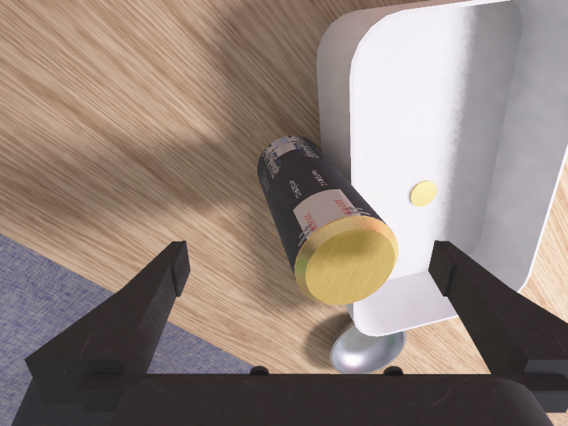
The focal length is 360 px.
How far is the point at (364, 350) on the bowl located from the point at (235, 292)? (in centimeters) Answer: 17.6
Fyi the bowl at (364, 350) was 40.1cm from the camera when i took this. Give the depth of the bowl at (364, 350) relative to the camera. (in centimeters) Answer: 40.1
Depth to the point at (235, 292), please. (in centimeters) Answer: 32.9
